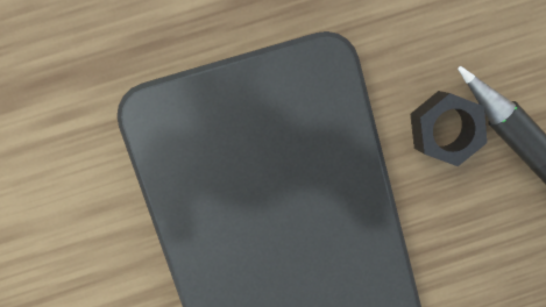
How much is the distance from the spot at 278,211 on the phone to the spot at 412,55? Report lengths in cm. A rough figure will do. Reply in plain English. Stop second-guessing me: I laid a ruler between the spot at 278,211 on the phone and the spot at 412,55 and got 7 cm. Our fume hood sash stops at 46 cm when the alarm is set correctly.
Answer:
The Euclidean distance from the spot at 278,211 on the phone to the spot at 412,55 measures 7 cm.
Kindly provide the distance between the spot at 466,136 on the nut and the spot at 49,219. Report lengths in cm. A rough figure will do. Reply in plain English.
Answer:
Measured in 3D, the distance from the spot at 466,136 on the nut to the spot at 49,219 is 15 cm.
